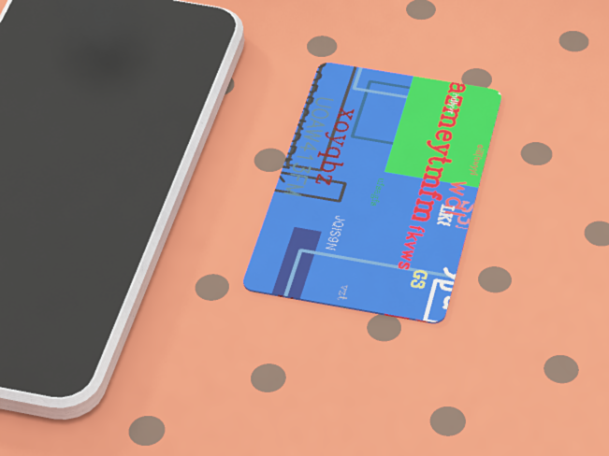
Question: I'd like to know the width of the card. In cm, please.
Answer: Roughly 5.4 cm.

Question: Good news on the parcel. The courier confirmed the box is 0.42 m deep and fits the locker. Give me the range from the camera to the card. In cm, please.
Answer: Roughly 49.1 cm.

